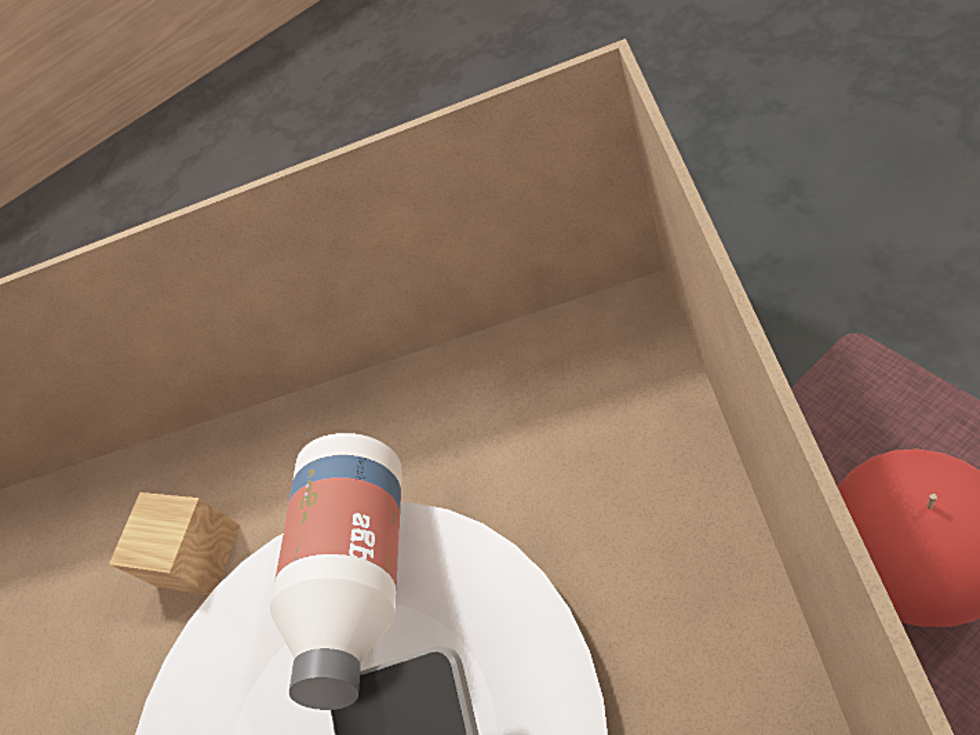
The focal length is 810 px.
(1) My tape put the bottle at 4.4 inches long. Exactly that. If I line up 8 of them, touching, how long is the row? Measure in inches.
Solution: 35.2 inches
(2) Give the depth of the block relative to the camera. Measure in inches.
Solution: ~15.1 inches
